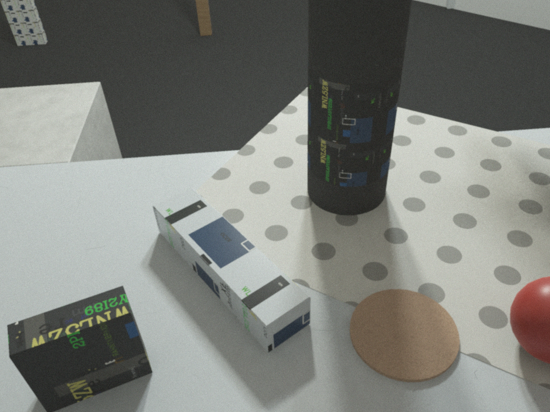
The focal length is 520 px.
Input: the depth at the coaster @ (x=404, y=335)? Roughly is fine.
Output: 43cm
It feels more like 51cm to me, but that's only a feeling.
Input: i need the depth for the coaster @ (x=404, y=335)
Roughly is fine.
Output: 43cm
